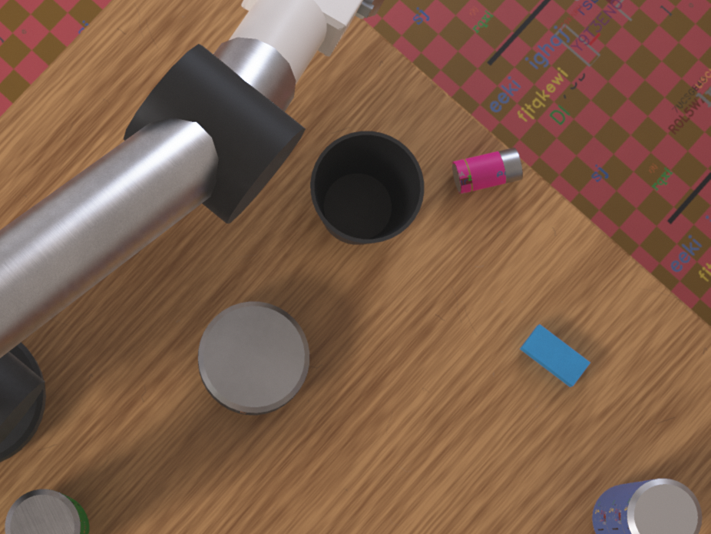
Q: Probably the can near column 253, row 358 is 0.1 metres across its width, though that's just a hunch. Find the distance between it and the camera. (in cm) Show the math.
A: Physical span ≈ 8.4 cm
Edge pixels: (198, 358), (309, 358)
Span in pixels = 309 - 198 = 111 px
Focal length ≈ 2020 px
Distance from the camera = focal length * physical span / span in pixels = 2020 * 8.4 / 111 = 152.9 cm
